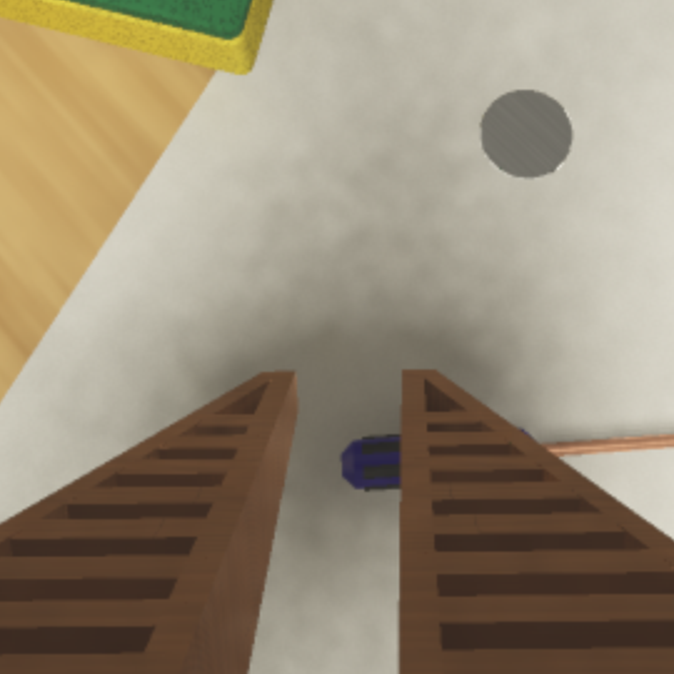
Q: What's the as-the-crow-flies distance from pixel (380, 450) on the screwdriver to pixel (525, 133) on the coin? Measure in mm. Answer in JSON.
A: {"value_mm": 90}
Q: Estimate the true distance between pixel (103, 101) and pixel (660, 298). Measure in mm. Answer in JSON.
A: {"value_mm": 153}
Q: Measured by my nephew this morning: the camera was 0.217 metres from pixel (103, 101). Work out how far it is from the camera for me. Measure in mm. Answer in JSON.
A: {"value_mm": 217}
